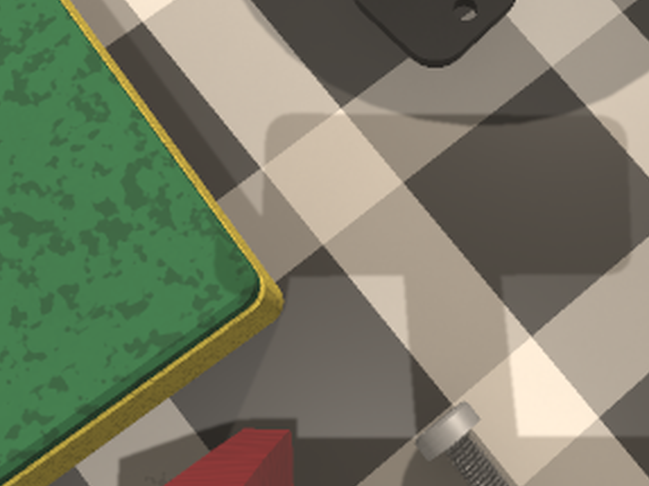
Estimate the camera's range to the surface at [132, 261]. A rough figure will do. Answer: 4 inches
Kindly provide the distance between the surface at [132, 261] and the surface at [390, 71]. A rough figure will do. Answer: 2 inches
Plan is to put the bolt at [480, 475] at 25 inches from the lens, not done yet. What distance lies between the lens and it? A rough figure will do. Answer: 5 inches
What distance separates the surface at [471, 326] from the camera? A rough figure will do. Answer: 5 inches
